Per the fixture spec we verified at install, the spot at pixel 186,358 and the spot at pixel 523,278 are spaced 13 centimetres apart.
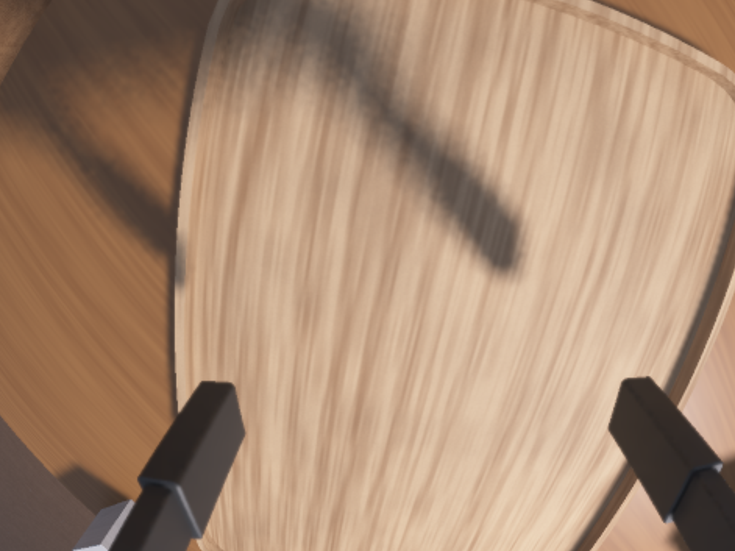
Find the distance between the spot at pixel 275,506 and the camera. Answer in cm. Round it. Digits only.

18

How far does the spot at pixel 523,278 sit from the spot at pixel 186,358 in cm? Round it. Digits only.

13

